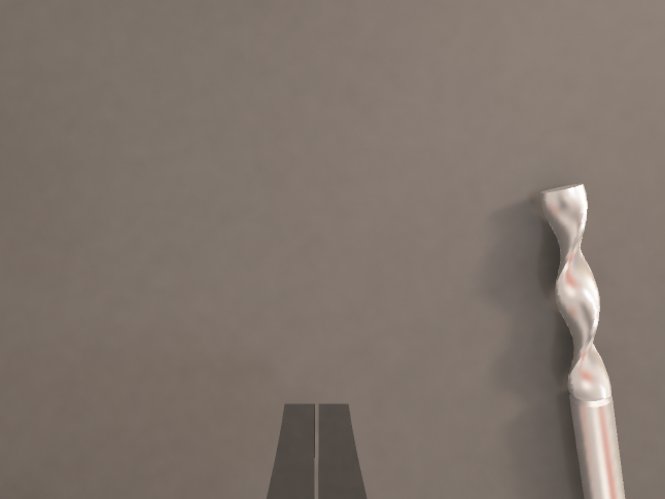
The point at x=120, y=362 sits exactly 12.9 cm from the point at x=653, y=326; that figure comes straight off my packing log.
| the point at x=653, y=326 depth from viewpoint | 12.7 cm |
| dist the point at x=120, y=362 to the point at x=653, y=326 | 12.9 cm |
